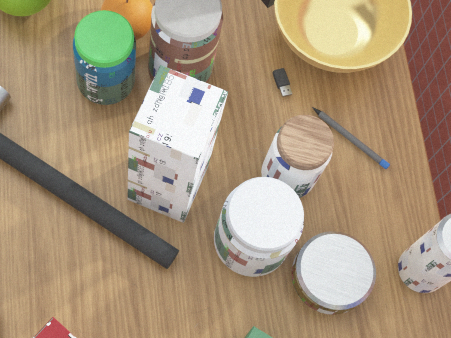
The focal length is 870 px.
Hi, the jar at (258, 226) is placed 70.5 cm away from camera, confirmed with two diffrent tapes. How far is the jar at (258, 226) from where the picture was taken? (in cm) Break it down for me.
Distance from the camera = 70.5 cm (given)
So the depth is 70.5 cm.
